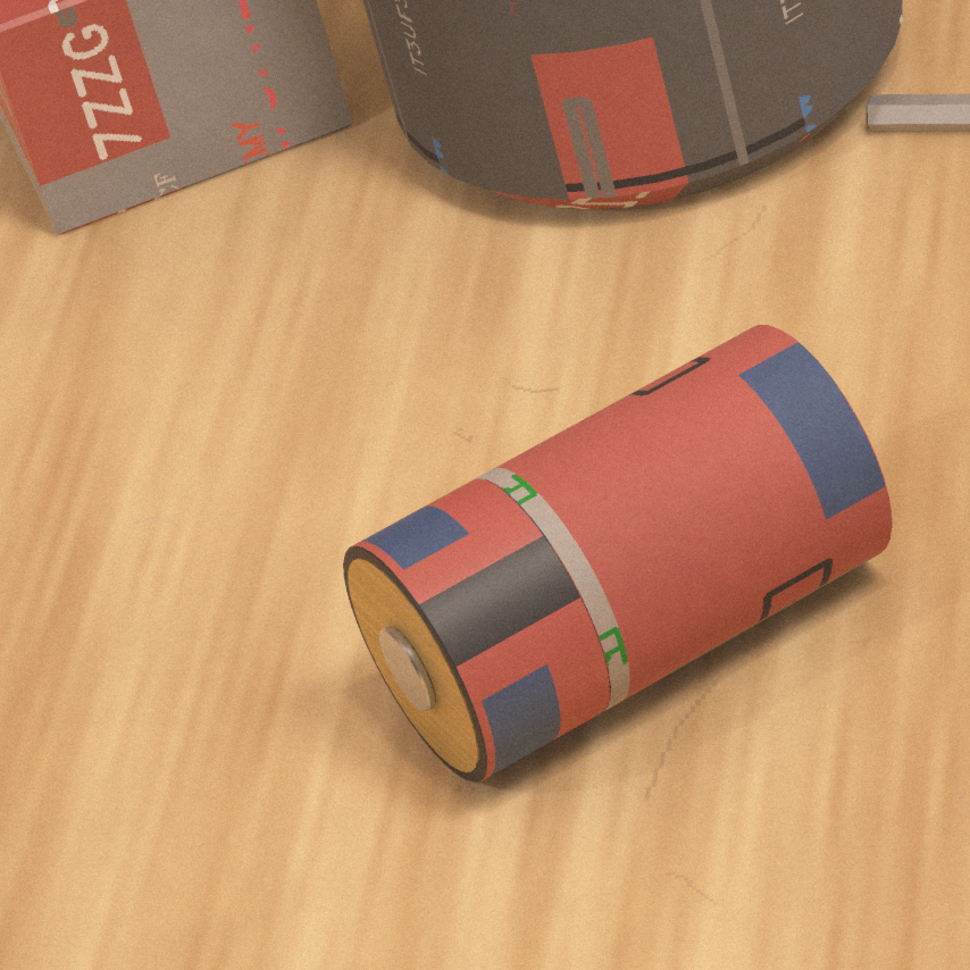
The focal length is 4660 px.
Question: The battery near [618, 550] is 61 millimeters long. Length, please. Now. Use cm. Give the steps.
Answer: Real span = 6.1 cm (as stated)
No estimate is needed, so the answer is 6.1 cm.
